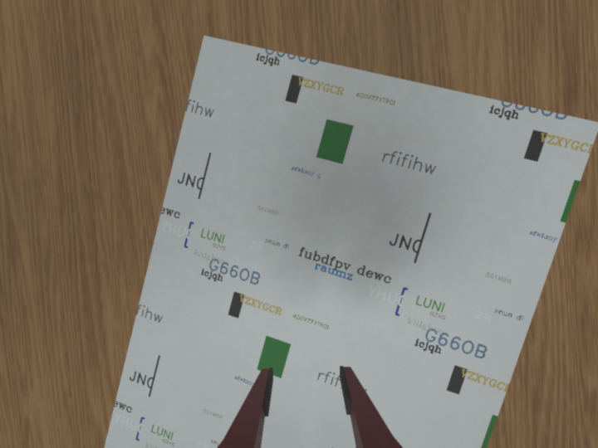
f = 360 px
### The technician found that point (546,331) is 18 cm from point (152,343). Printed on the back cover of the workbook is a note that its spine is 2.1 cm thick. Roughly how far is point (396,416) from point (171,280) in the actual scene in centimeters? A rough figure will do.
12

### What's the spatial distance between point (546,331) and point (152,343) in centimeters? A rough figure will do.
18

